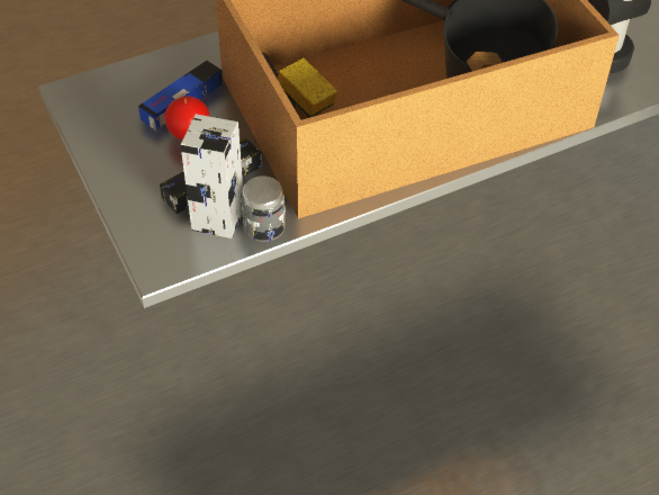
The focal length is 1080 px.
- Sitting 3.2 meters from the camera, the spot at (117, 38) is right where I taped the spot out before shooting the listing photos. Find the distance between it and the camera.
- 3.2 meters
